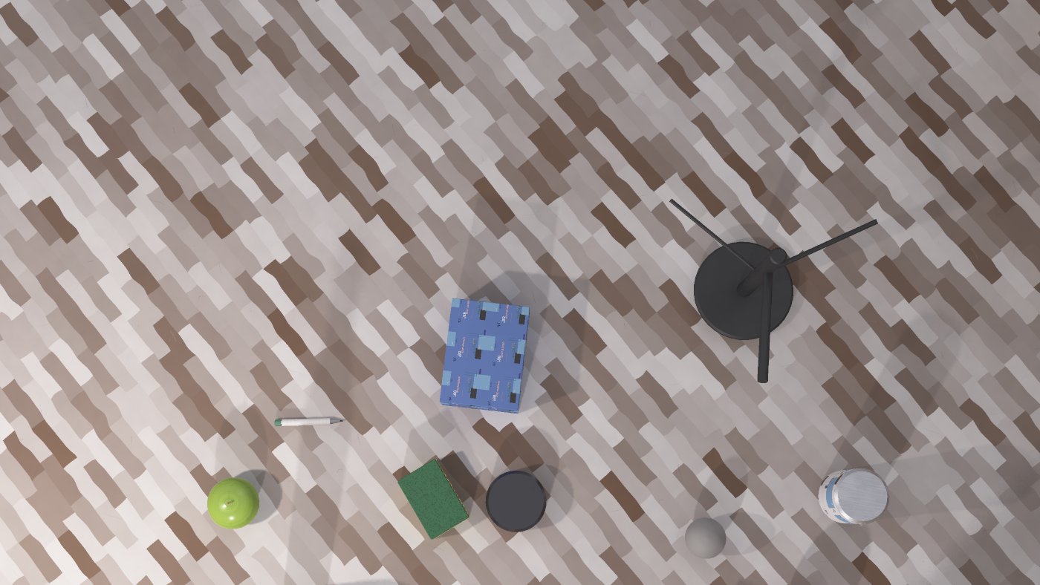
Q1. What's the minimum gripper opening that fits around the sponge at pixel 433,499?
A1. 0.06 m

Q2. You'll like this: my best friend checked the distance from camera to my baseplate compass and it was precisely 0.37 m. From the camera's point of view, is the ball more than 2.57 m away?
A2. no

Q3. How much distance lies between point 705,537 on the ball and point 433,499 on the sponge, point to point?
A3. 0.38 m

